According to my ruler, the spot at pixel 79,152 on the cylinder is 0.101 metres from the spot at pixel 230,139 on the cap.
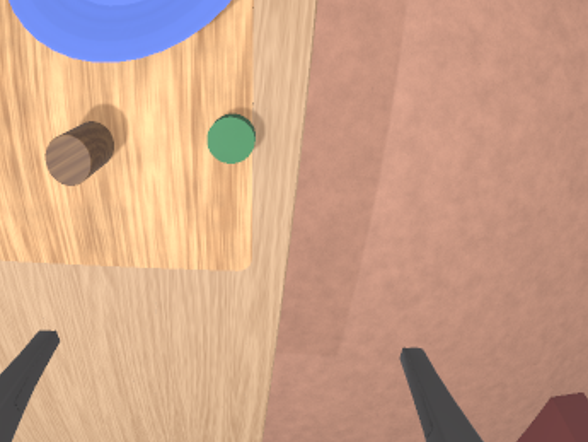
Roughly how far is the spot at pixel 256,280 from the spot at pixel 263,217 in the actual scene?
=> It comes to 0.058 metres.
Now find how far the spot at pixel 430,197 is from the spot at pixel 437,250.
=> I get 0.141 metres.
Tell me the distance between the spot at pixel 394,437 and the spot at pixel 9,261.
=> 1.351 metres
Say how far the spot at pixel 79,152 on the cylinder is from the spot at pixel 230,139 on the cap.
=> I'll go with the given 0.101 metres.
